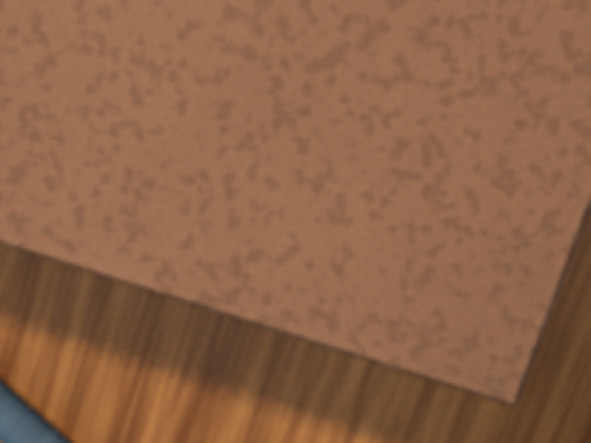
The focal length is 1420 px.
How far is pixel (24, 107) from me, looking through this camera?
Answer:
Approximately 20.4 centimeters.
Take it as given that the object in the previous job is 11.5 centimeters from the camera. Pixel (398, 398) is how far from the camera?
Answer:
Approximately 24.2 centimeters.
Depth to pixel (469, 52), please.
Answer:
Approximately 19.5 centimeters.
